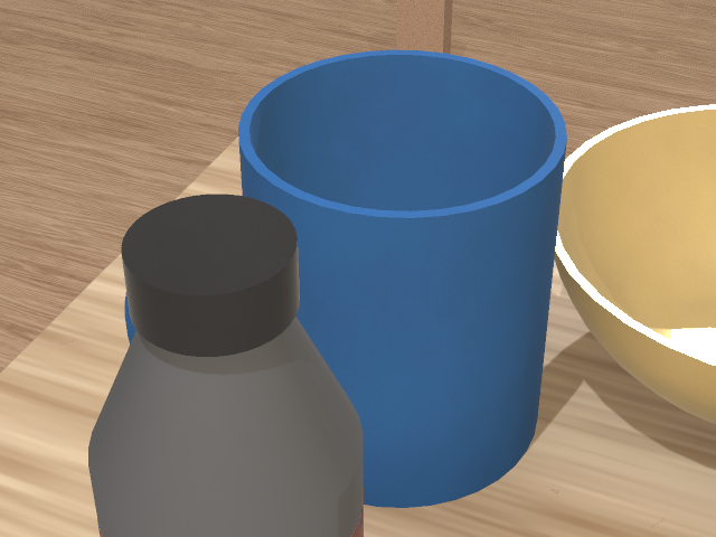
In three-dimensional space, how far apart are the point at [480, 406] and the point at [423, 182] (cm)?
Approximately 8.3 cm.
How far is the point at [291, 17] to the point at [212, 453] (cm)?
Approximately 242.7 cm.
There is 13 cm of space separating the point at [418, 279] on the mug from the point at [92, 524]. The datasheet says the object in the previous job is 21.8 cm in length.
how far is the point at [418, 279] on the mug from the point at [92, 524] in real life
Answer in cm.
13 cm.
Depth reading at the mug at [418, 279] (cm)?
Approximately 35.4 cm.
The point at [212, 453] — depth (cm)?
Approximately 24.3 cm.
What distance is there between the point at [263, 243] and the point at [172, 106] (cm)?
Approximately 224.6 cm.
